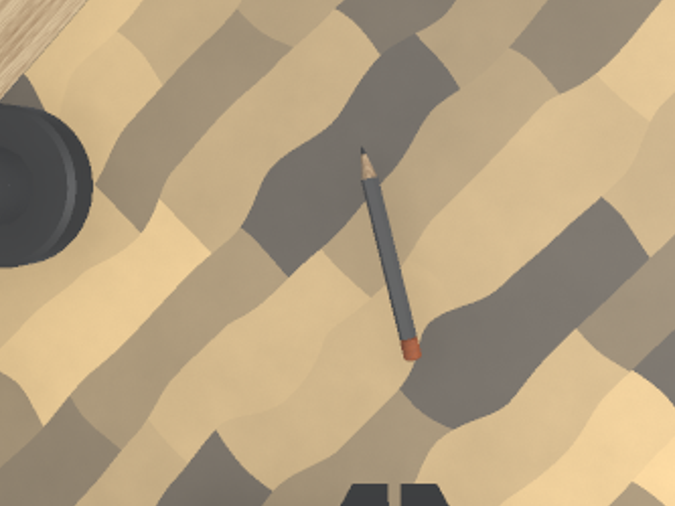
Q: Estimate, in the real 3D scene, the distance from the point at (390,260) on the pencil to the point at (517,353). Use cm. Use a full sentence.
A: Measured point to point, the point at (390,260) on the pencil and the point at (517,353) are 8.1 centimetres apart.
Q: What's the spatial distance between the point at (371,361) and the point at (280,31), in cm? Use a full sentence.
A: The 3D distance between the point at (371,361) and the point at (280,31) comes to 18.2 centimetres.
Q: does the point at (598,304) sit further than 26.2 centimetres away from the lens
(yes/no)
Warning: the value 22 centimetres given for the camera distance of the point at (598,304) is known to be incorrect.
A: yes
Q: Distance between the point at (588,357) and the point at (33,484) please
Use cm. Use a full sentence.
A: Taking depth into account, the point at (588,357) and the point at (33,484) are 31.8 centimetres apart.
